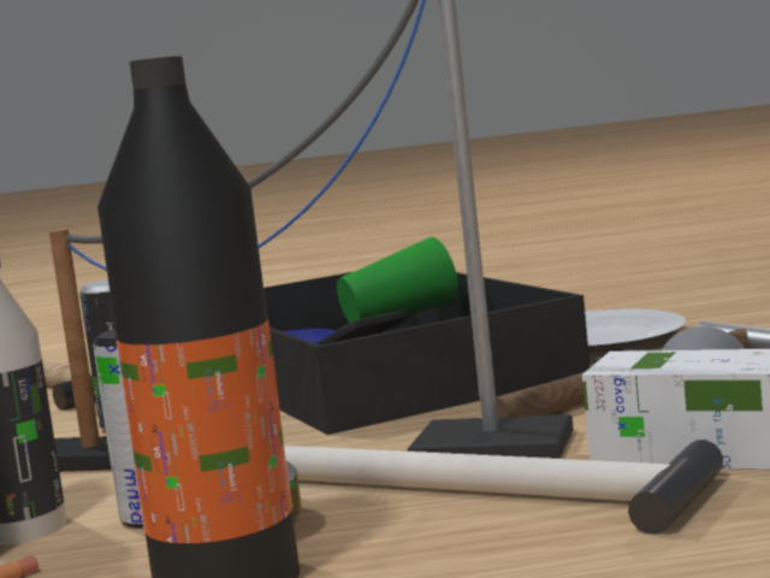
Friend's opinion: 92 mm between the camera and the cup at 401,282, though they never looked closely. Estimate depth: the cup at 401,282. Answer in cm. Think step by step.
True size ≈ 5.6 cm
Edges: (388, 257), (405, 309)
Size in pixels = √((405 − 388)² + (309 − 257)²) = 55 px
Focal length ≈ 1340 px
Distance = focal length × true size ÷ size in pixels = 1340 × 5.6 ÷ 55 = 136.4 cm
